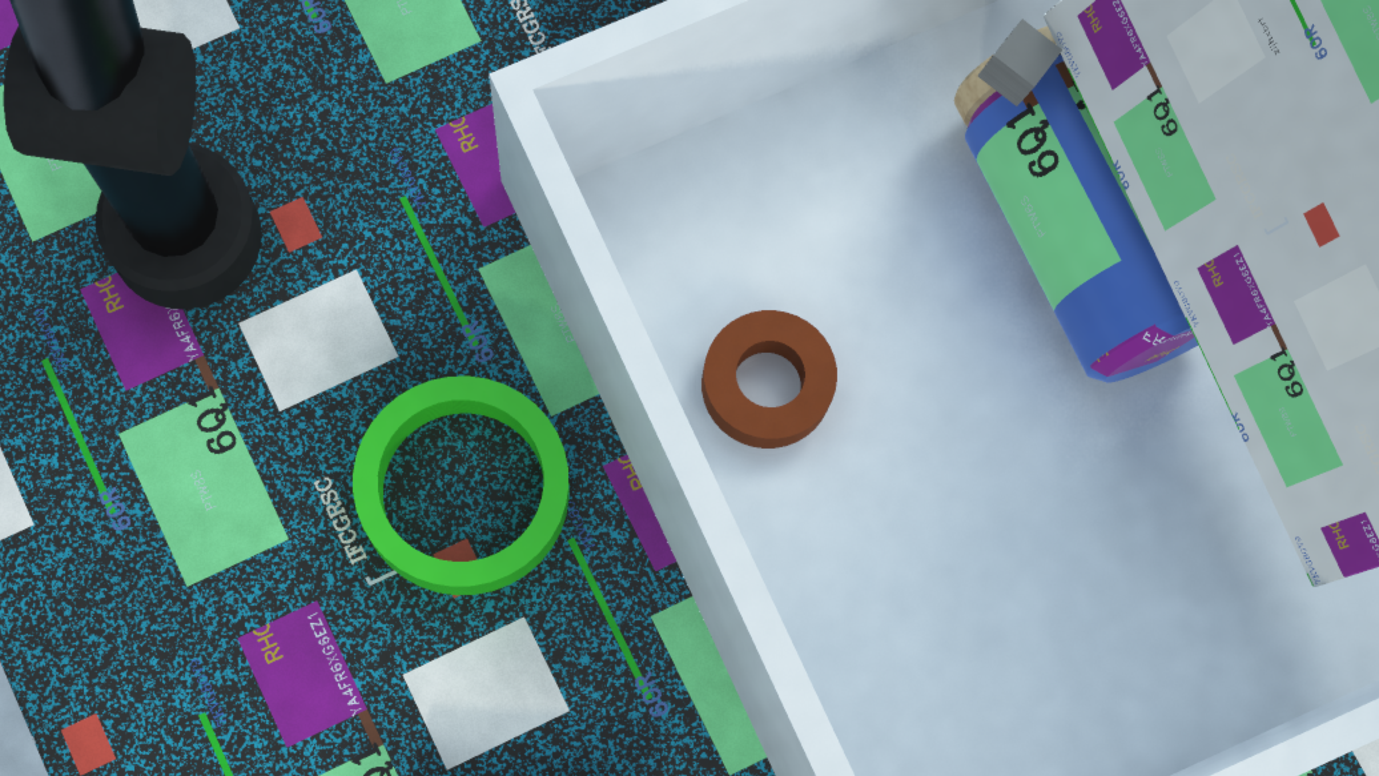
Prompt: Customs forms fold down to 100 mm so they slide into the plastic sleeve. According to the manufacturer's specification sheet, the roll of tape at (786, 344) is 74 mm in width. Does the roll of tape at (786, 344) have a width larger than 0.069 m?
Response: Yes.

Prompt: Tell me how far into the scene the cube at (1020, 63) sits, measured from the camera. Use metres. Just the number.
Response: 0.997

